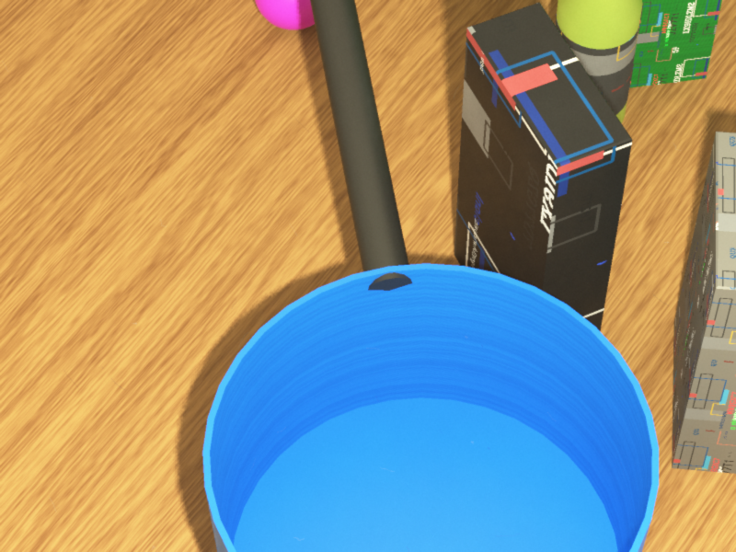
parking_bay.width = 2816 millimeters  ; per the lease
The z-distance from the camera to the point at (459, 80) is 1173 millimeters.
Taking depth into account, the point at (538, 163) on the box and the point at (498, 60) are 53 millimeters apart.
